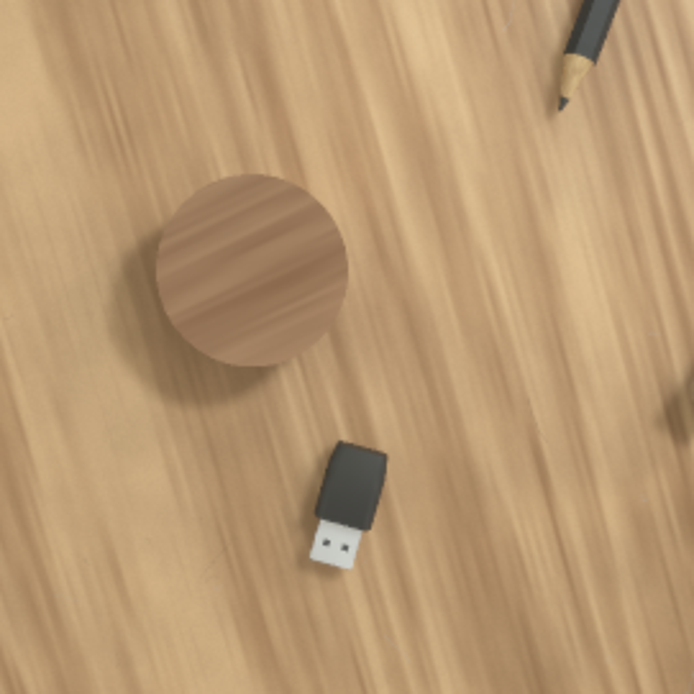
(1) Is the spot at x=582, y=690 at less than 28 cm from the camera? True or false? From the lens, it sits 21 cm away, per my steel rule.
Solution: true
